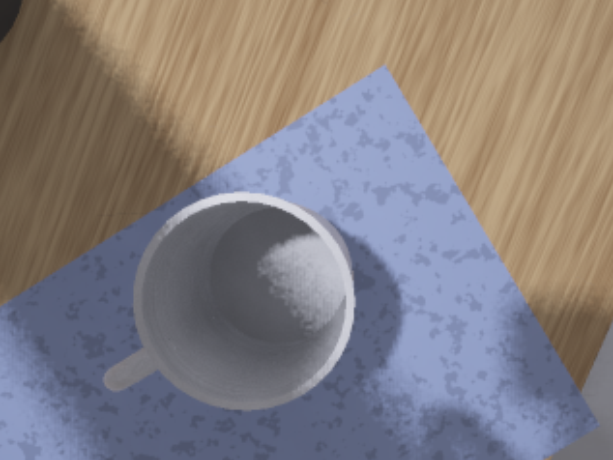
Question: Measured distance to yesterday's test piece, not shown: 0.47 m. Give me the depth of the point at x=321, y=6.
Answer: Around 0.291 m.

